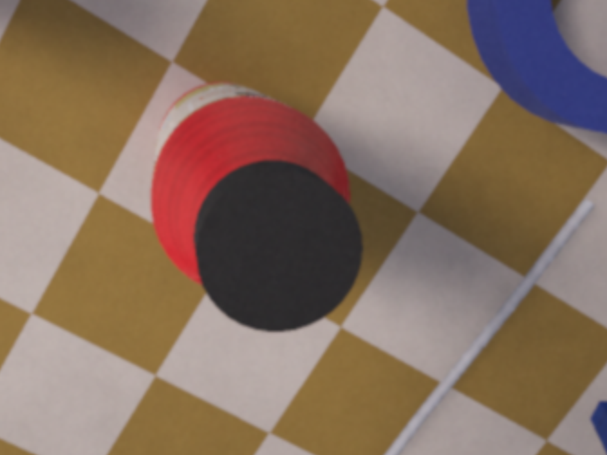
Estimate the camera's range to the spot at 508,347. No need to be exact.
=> The camera is separated from the spot at 508,347 by 31 centimetres.
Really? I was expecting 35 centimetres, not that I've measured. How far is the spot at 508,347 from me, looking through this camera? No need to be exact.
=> The range from the camera to the spot at 508,347 is 31 centimetres.
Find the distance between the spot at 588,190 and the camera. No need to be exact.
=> The camera sees the spot at 588,190 at a depth of 30 centimetres.
